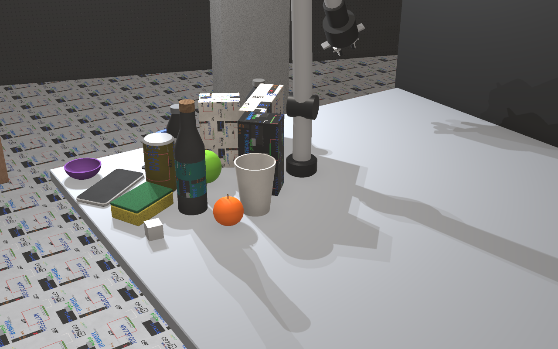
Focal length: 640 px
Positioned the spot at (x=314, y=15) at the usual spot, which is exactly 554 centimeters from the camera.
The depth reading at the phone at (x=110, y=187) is 154 centimeters.
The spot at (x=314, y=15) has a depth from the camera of 554 centimeters.
